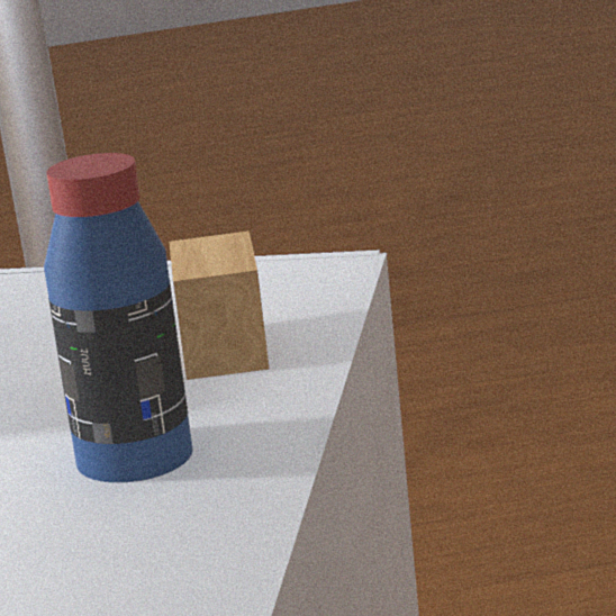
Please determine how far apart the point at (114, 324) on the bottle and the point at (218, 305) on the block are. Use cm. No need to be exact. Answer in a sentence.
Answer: Between the point at (114, 324) on the bottle and the point at (218, 305) on the block, the distance is 10 centimeters.
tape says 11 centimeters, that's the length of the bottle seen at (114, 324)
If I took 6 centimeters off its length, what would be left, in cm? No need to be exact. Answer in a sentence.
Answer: Going by the figure you gave, it's 5 centimeters.
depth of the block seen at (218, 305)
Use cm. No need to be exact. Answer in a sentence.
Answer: The range from the camera to the block seen at (218, 305) is 66 centimeters.
